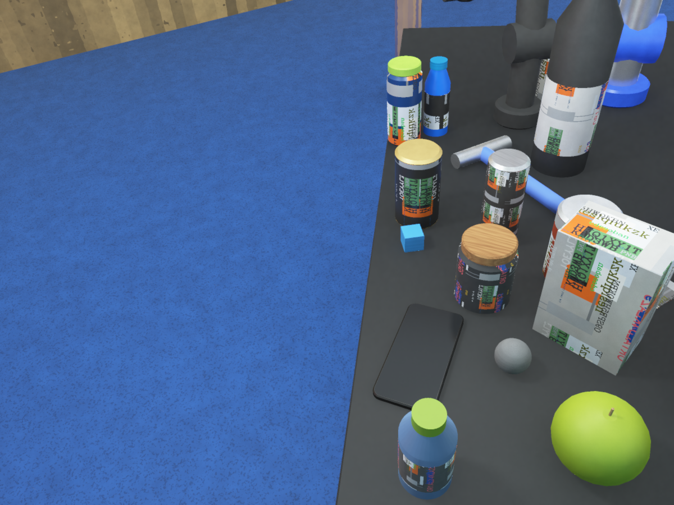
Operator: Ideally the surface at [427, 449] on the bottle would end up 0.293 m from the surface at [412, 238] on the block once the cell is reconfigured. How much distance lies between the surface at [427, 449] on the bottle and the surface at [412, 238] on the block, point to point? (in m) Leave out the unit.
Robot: 0.352
